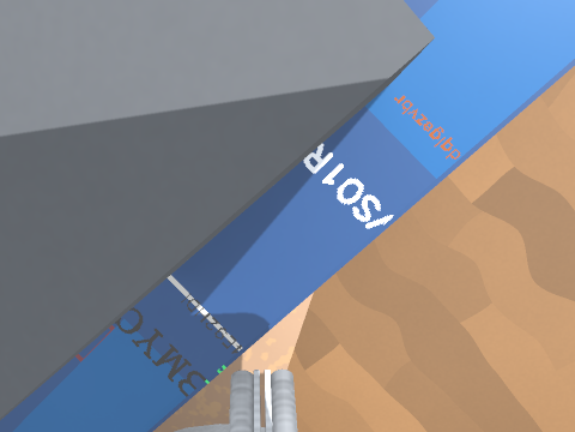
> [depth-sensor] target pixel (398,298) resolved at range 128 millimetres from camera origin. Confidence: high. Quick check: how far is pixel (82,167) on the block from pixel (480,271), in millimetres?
110
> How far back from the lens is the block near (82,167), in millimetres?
33
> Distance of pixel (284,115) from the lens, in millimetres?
30
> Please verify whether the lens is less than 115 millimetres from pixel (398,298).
Nope
